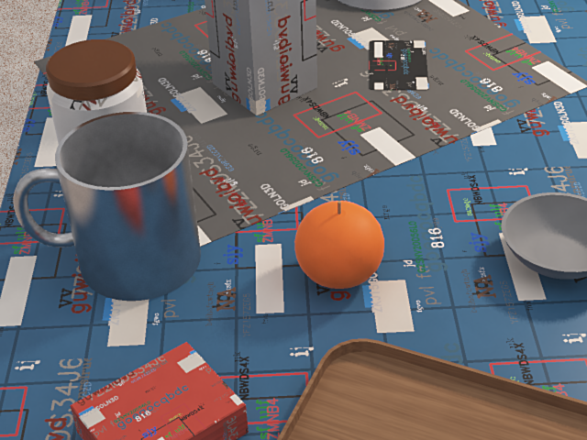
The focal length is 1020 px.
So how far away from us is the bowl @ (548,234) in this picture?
Around 30 inches.
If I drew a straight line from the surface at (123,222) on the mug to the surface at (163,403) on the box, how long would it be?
roughly 5.1 inches
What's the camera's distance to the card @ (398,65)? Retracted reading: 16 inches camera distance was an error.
Maybe 37.5 inches.
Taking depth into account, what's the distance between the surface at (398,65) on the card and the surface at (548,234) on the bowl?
Around 10.4 inches.
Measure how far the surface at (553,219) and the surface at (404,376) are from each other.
I'd say 7.5 inches.
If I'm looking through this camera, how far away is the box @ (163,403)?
Roughly 24.4 inches from the viewpoint.
